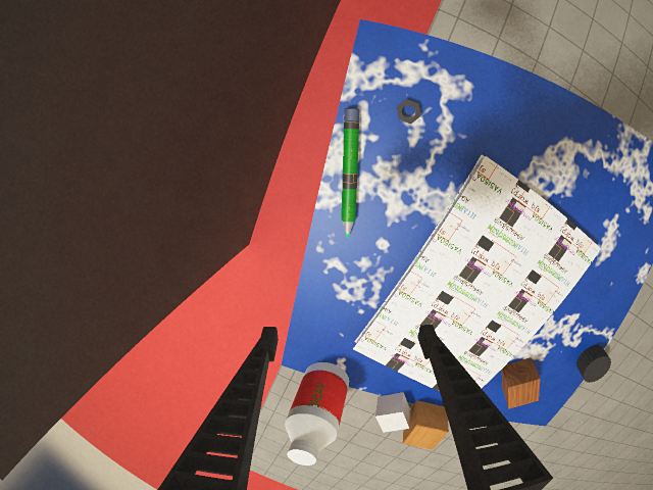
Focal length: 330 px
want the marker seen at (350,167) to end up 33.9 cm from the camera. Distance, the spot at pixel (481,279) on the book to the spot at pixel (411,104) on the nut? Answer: 17.4 cm.
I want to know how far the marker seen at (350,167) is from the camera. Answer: 28.2 cm.
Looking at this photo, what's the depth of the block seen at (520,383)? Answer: 29.6 cm.
